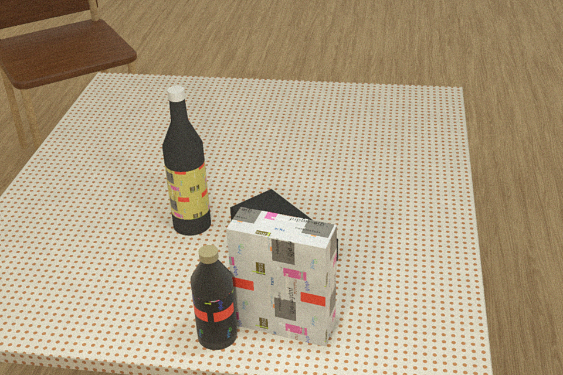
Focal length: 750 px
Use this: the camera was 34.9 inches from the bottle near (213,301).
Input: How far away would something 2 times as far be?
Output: 69.8 inches
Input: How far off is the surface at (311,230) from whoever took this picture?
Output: 34.2 inches
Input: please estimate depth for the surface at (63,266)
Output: 42.3 inches
